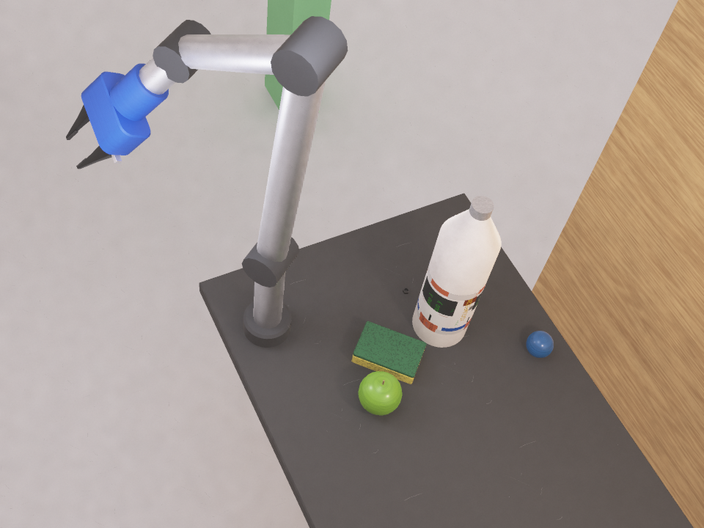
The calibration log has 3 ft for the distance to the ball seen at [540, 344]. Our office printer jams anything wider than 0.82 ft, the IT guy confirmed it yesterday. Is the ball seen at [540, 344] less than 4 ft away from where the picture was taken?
yes
